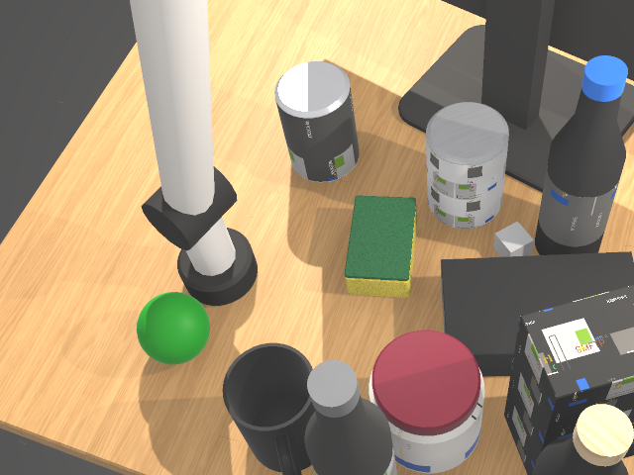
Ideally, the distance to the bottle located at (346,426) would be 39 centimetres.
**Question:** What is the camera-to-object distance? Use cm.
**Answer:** 50.4

